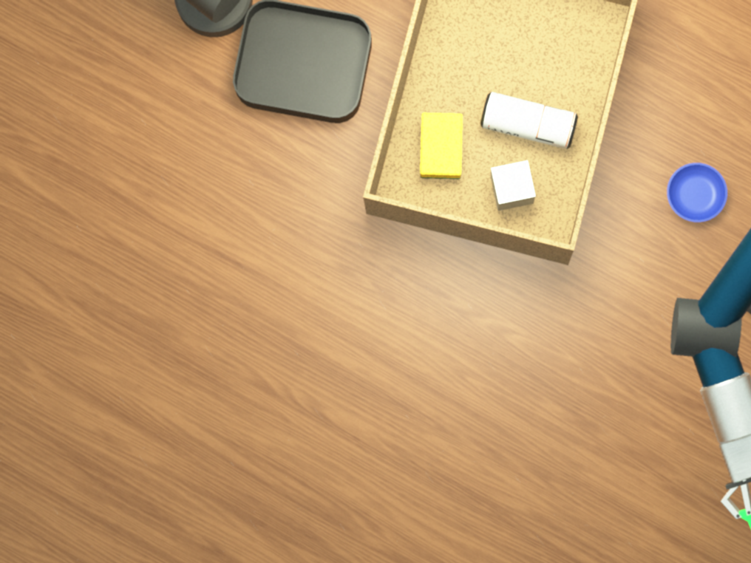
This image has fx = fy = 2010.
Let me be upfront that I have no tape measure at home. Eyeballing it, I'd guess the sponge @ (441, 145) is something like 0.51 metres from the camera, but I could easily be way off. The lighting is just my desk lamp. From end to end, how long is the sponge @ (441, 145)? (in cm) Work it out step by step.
Distance from the camera ≈ 288.0 cm
Edge pixels: (440, 178), (442, 113)
Size in the image = √((442 − 440)² + (178 − 113)²) = 65 px
Actual size = distance from the camera × size in the image / focal length = 288.0 × 65 / 2010 = 9.3 cm
